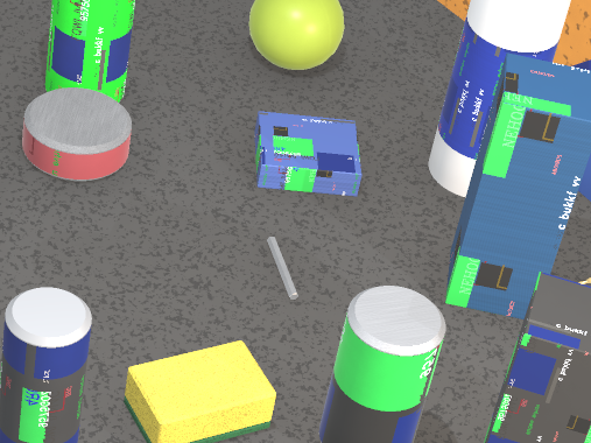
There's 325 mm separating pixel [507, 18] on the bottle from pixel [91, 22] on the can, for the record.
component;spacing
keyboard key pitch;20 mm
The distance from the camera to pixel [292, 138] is 1446 mm.
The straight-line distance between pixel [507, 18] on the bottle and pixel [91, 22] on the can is 325 mm.
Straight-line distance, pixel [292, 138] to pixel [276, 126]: 18 mm.
